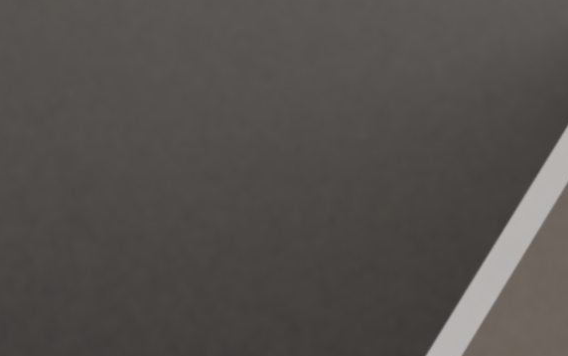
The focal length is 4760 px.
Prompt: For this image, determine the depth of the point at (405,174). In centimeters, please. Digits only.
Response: 110.8

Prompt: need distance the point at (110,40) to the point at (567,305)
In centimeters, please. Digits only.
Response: 16.9

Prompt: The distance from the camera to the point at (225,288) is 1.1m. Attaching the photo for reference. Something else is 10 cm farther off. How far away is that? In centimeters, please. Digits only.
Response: 120

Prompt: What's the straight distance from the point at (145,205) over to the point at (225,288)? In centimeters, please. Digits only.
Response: 2.8

